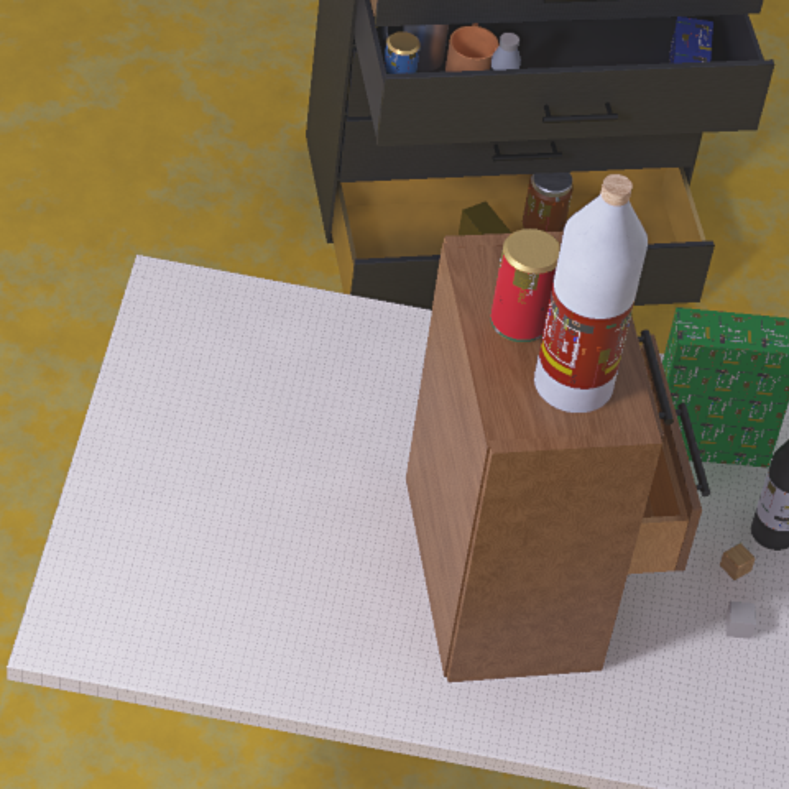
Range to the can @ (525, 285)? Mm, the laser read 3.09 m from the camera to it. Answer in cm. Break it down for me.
Distance from the camera = 309.0 cm, as given
No estimate is needed, so the answer is 309.0 cm.
